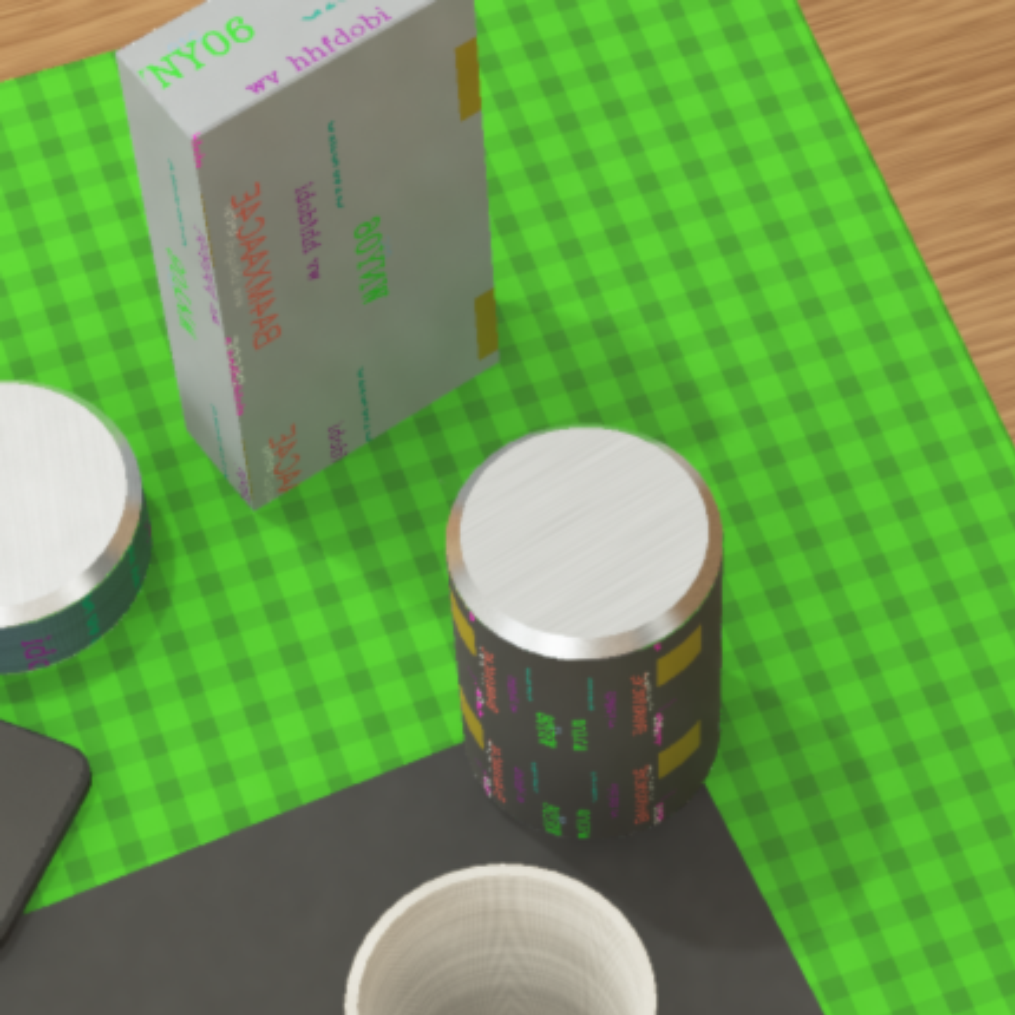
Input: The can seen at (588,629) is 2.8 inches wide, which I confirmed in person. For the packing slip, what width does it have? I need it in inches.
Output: 2.8 inches
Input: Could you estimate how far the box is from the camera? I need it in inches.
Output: 44.7 inches
